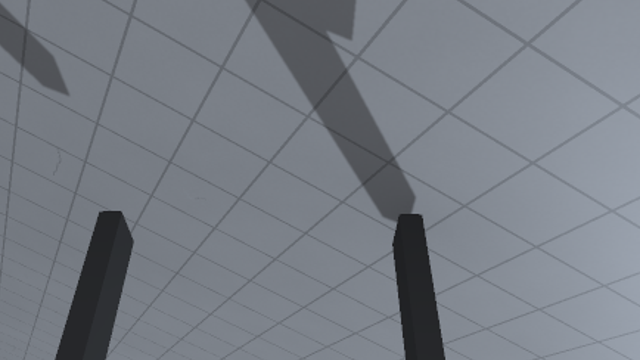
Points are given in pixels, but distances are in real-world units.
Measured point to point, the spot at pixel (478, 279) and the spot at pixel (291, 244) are 5.1 centimeters apart.
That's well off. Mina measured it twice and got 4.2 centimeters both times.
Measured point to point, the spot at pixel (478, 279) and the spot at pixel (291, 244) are 4.2 centimeters apart.
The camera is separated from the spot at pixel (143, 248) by 15.6 centimeters.
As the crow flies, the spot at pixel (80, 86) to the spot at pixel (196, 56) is 3 centimeters.
